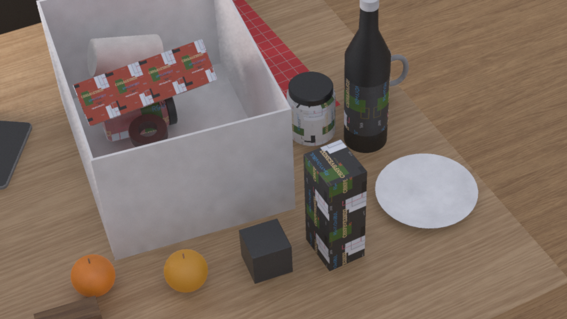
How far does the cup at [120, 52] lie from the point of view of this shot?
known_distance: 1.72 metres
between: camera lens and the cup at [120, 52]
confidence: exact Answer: 1.72 metres
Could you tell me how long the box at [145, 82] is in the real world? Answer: Approximately 0.2 metres
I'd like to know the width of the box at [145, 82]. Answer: Approximately 0.07 metres
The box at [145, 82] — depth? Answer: Approximately 1.57 metres
